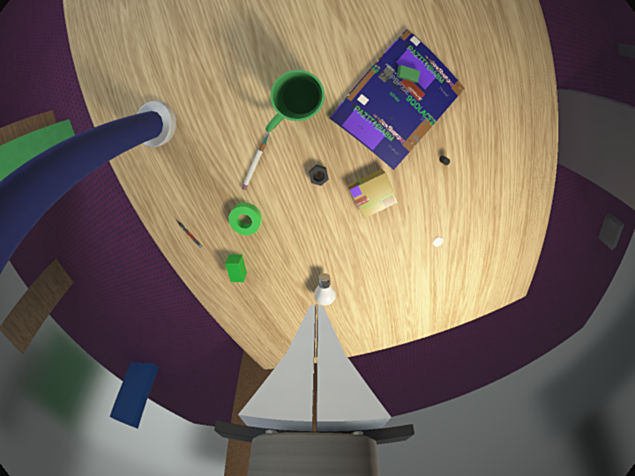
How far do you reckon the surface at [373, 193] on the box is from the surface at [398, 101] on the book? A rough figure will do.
around 17 cm
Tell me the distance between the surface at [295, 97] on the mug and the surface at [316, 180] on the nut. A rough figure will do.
around 15 cm
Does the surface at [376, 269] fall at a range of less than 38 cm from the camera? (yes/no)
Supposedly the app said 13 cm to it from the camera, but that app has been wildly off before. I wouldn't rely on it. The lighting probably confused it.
no
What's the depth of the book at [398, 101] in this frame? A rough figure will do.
around 35 cm
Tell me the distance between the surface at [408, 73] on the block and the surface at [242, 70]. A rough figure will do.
around 27 cm
